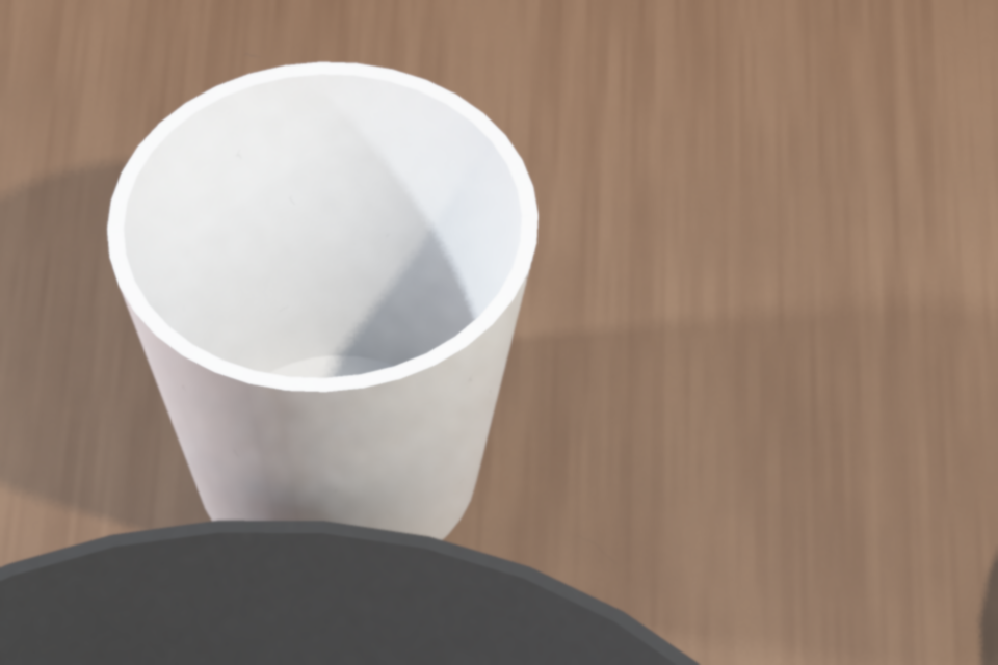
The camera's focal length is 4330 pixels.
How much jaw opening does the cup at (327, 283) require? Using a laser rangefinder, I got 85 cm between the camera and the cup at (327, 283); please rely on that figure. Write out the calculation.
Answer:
Depth: about 85.0 cm (given)
Opposite edges: (117, 277), (518, 312)
Apparent size = sqrt((518 - 117)^2 + (312 - 277)^2) = 403 px
Physical size = depth * apparent size / focal length = 85.0 * 403 / 4330 = 7.9 cm
